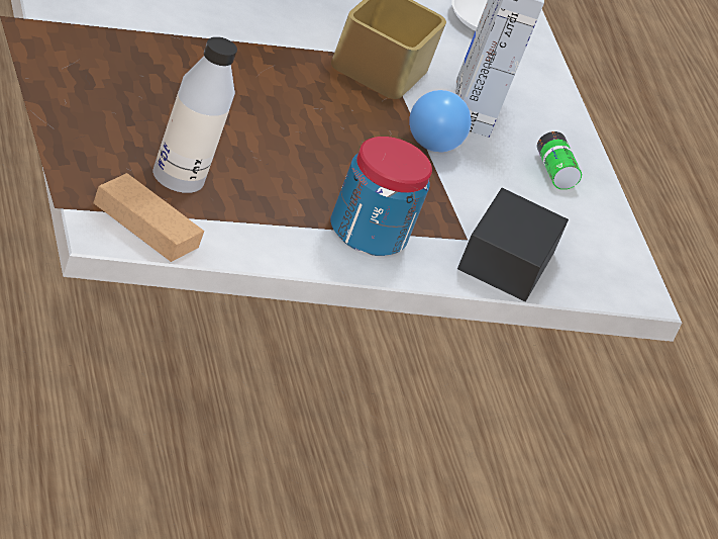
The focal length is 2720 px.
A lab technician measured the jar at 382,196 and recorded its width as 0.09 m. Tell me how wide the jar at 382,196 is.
0.09 m wide.

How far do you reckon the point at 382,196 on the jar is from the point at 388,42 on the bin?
I get 0.35 m.

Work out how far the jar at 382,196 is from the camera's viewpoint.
The camera is 3.02 m from the jar at 382,196.

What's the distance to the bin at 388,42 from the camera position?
It's 3.31 m away.

